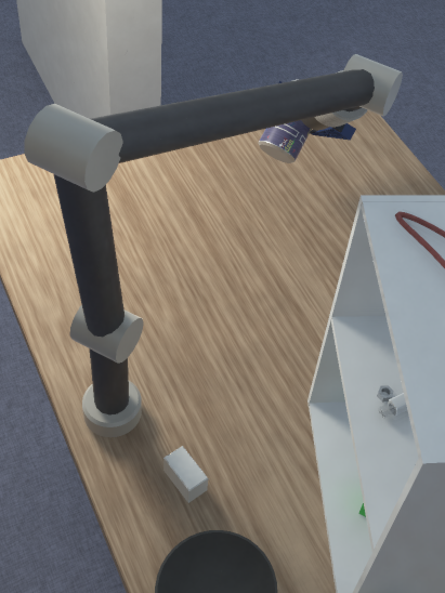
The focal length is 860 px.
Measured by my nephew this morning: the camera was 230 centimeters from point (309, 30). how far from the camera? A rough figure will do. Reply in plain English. It's 230 centimeters away.
